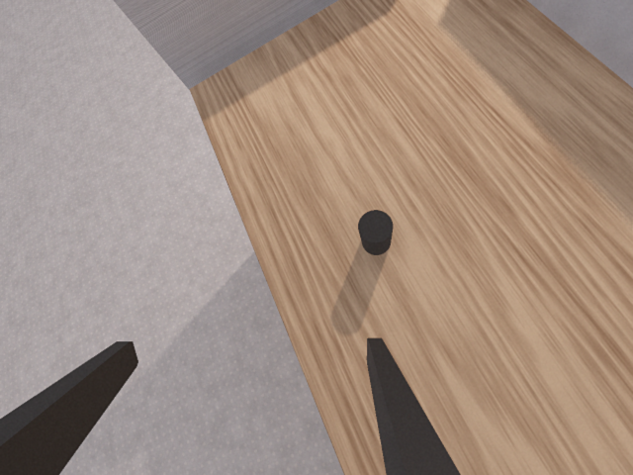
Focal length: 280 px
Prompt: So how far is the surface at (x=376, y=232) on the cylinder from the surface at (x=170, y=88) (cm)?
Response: 200.9

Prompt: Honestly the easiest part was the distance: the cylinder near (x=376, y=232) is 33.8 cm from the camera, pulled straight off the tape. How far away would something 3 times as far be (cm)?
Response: 101.4

